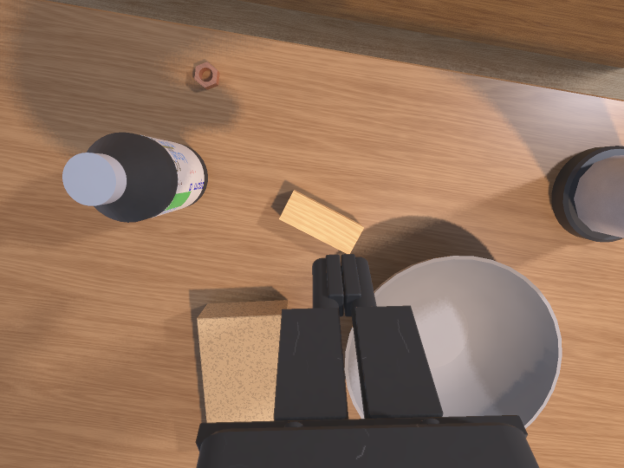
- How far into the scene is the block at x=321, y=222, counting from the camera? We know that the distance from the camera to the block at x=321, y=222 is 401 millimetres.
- 401 millimetres
